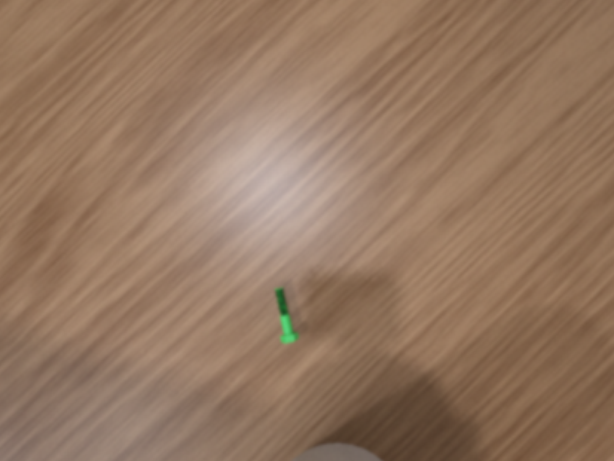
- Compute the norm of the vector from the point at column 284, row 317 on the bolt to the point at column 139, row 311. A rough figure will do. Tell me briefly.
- My estimate is 7 centimeters.
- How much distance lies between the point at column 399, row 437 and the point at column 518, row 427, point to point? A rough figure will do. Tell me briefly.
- Just about 6 centimeters.
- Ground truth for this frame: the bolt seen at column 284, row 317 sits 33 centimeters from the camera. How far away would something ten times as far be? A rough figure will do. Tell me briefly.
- That would be 330 centimeters.
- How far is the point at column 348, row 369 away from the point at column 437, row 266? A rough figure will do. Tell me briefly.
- Straight line: 7 centimeters.
